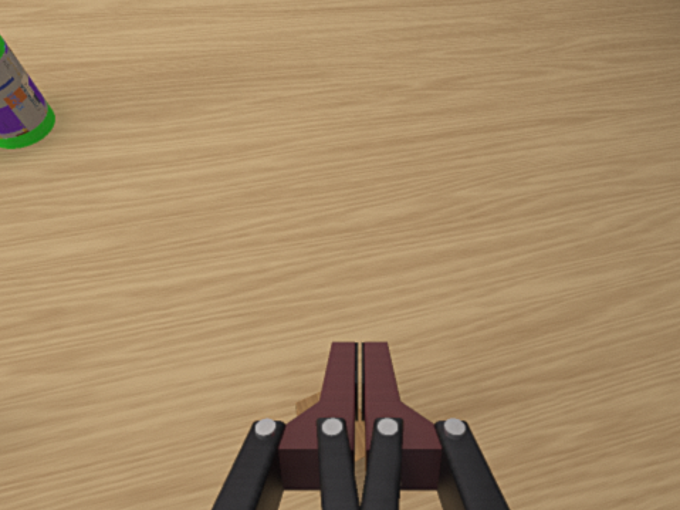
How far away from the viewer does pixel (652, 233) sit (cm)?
The scene depth at pixel (652, 233) is 43.2 cm.
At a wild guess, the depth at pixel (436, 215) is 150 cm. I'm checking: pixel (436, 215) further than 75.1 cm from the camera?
No
